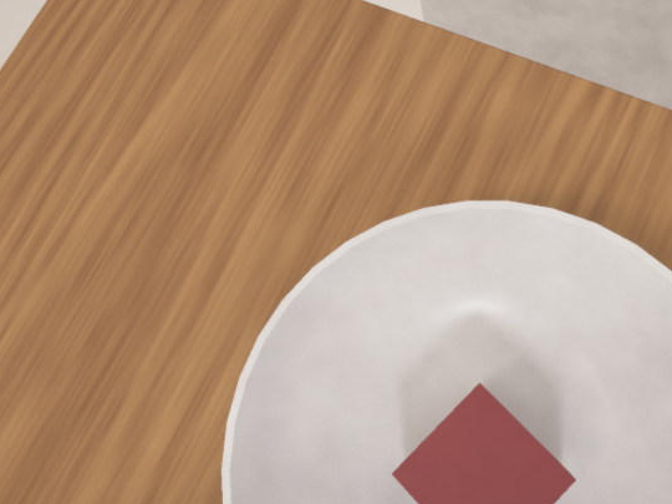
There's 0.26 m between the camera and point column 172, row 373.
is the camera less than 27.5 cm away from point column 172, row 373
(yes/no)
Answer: Yes.
